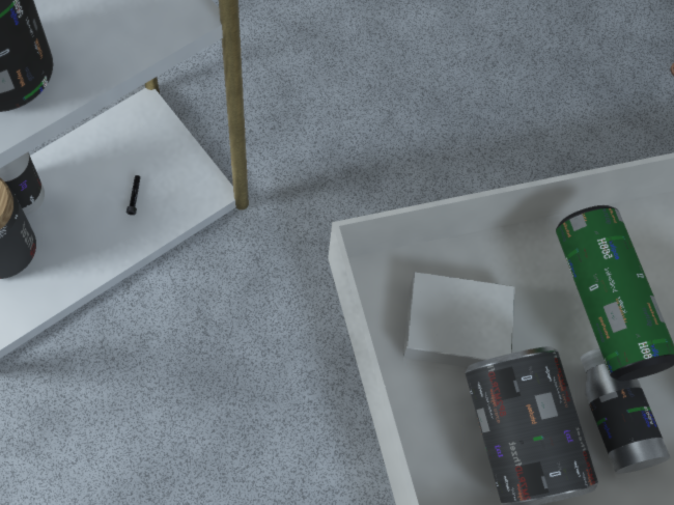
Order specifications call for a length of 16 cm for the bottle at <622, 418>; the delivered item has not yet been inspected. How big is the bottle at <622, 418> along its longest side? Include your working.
Distance from the camera ≈ 79.6 cm
Edges: (596, 348), (644, 468)
Span in the image = √((644 − 596)² + (468 − 348)²) = 129 px
Focal length ≈ 1000 px
True span = distance from the camera × span in the image / focal length = 79.6 × 129 / 1000 = 10.3 cm
